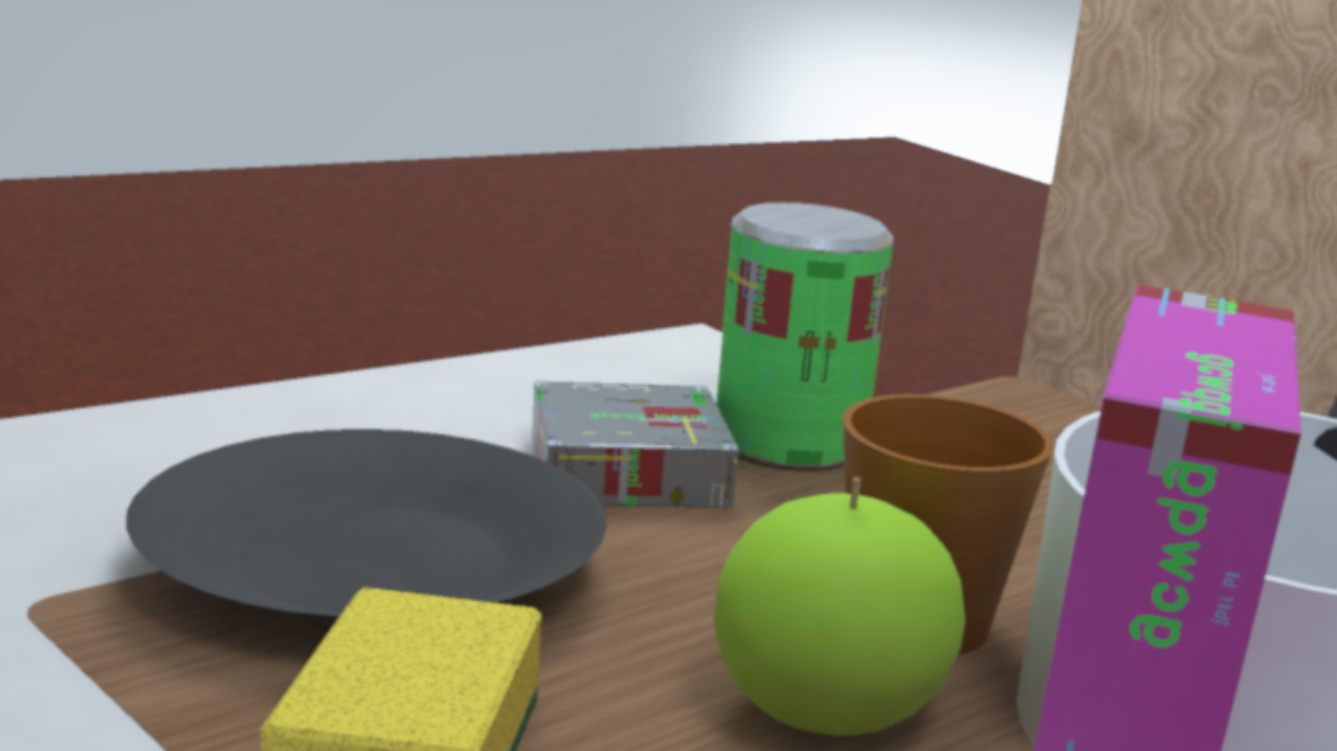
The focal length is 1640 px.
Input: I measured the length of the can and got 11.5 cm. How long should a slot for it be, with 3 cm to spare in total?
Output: That comes to 14.5 cm.
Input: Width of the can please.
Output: 6.6 cm
